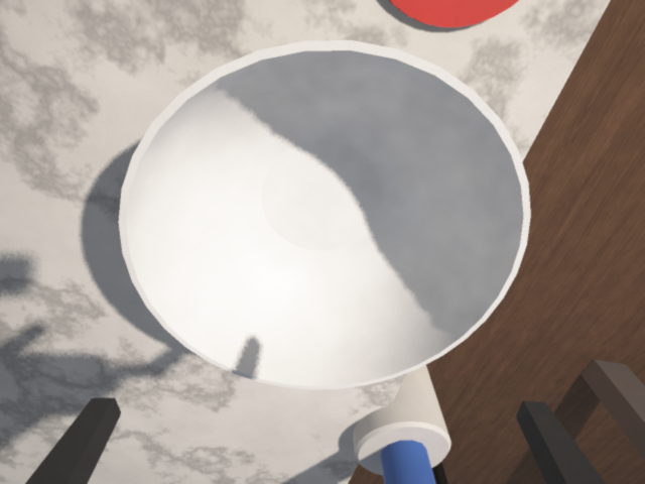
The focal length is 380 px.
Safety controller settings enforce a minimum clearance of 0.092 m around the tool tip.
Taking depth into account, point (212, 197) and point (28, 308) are 0.176 m apart.
